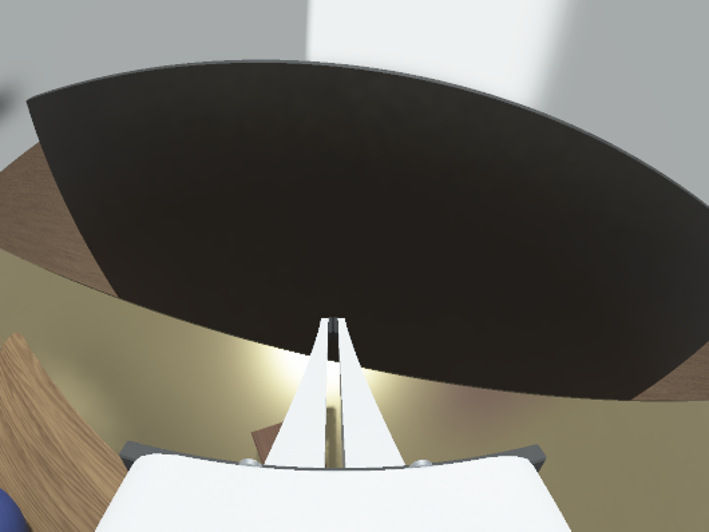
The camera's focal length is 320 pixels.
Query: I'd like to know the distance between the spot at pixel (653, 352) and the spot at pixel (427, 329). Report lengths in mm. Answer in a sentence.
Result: The 3D distance between the spot at pixel (653, 352) and the spot at pixel (427, 329) comes to 580 millimetres.
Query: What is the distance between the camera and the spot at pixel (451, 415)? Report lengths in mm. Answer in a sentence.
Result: The spot at pixel (451, 415) is at a depth of 164 millimetres.
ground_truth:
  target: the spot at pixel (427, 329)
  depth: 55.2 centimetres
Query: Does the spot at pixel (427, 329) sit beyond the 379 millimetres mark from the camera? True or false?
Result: true
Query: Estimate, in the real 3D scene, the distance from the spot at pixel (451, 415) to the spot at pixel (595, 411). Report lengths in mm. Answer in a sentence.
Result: The vector from the spot at pixel (451, 415) to the spot at pixel (595, 411) has a length of 121 millimetres.
